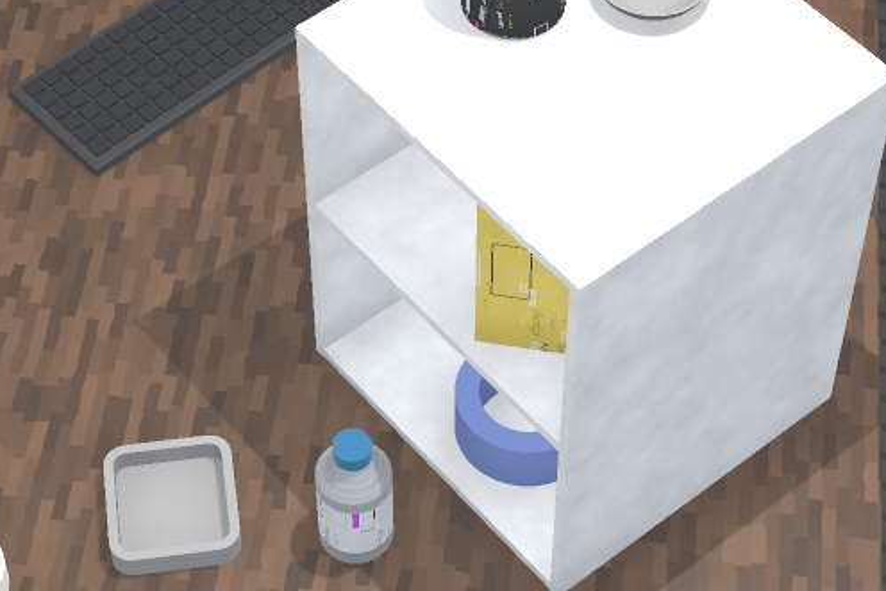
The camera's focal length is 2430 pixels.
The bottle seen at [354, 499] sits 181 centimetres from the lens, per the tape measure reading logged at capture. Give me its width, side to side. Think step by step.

Depth = 181.0 cm (your figure)
Edges: (317, 496), (392, 496)
Span in pixels = 392 - 317 = 75 px
Real span = depth × span in pixels / focal length = 181.0 × 75 / 2430 = 5.6 cm
